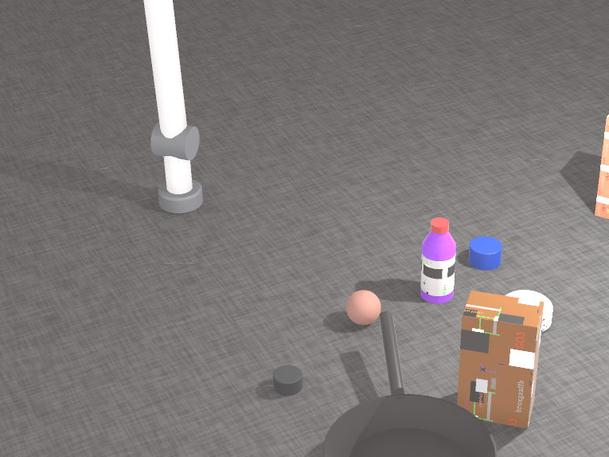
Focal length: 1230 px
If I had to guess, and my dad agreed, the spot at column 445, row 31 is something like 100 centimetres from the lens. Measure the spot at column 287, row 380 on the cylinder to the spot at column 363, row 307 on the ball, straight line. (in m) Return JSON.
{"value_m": 0.2}
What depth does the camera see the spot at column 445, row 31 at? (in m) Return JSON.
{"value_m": 2.99}
